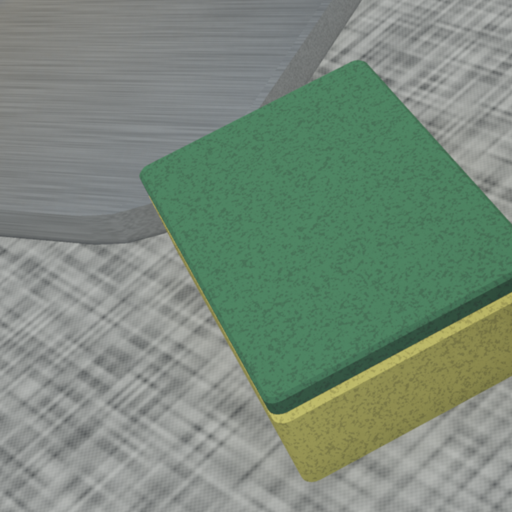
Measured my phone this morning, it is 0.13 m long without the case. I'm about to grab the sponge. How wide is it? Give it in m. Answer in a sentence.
For the sponge, the width is 0.073 m.

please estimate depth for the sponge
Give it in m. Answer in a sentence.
Seen from the camera, the sponge lies at a depth of 0.373 m.

